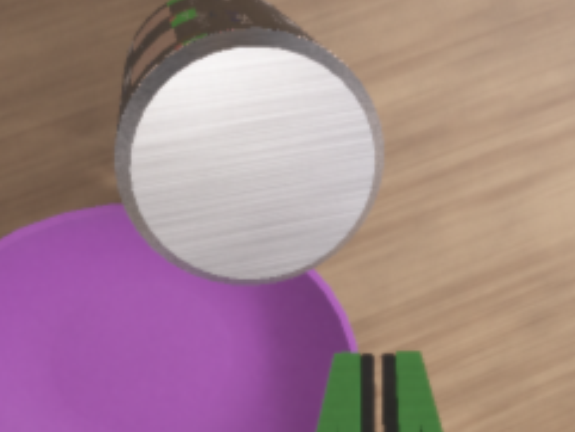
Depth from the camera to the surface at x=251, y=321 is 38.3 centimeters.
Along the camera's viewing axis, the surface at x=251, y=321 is 38.3 centimeters out.
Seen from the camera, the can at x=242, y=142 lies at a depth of 22.7 centimeters.
